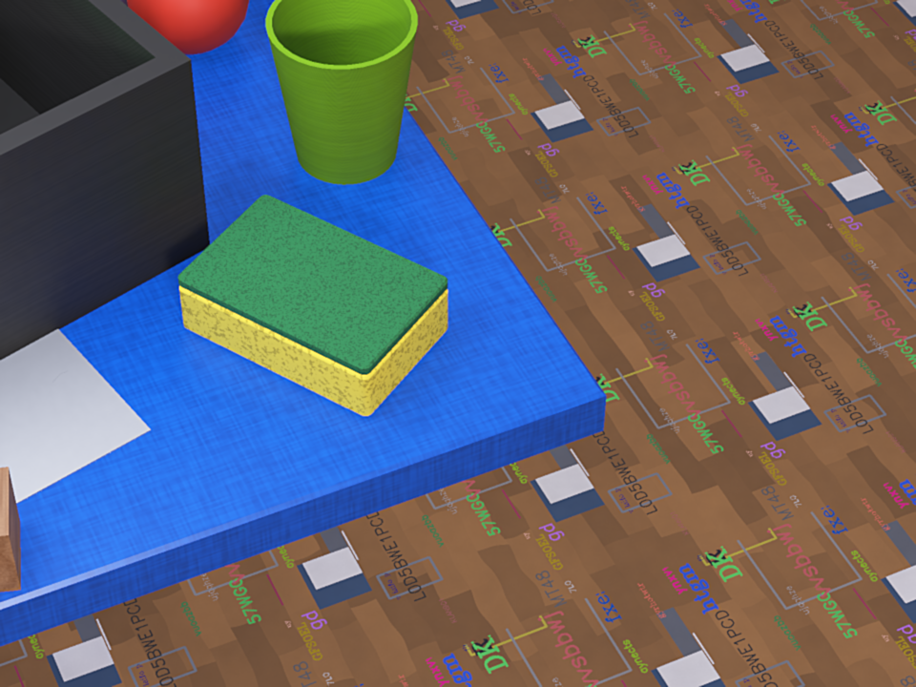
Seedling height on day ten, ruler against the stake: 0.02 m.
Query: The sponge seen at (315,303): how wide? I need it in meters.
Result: Maybe 0.077 m.
